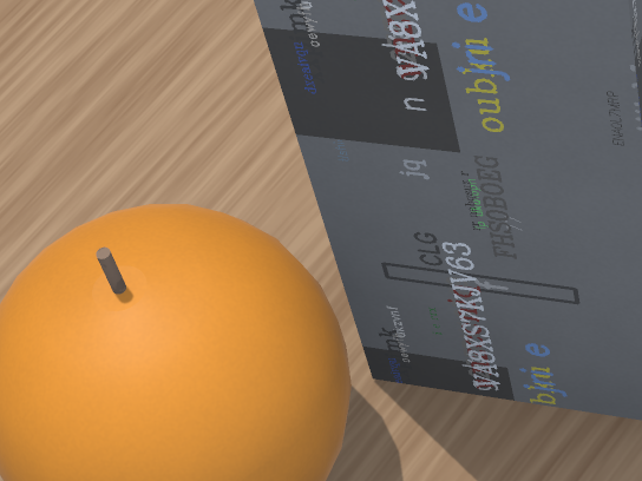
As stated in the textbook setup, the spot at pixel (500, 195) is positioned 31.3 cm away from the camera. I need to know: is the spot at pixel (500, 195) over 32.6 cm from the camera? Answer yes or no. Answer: no
